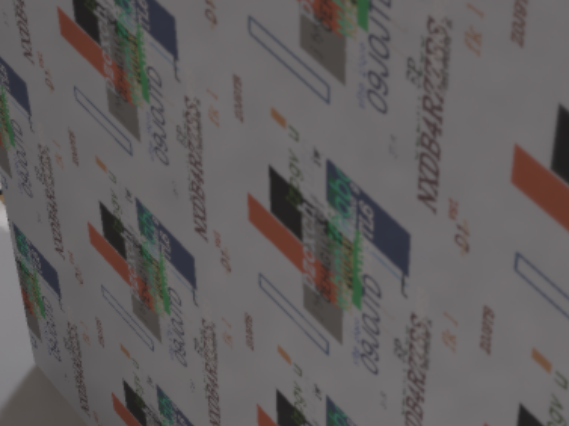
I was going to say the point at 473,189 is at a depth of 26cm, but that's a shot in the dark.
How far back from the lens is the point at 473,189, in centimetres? 26.8cm
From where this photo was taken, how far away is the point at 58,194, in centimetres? 43.2cm
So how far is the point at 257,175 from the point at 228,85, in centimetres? 1.9cm
